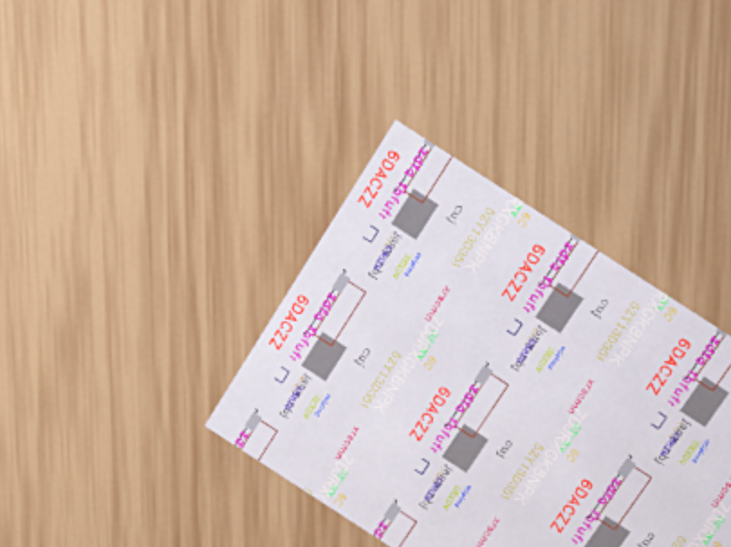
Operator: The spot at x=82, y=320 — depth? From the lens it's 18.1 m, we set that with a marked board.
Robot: About 18.1 in, going by the photo. Is 18.1 m a typo?
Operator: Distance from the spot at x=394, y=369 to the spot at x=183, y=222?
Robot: I'd say 5.8 in.
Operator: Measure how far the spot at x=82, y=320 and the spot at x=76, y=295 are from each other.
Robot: That's roughly 0.6 in.
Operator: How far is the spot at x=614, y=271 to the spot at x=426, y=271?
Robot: The distance is about 4.2 in.
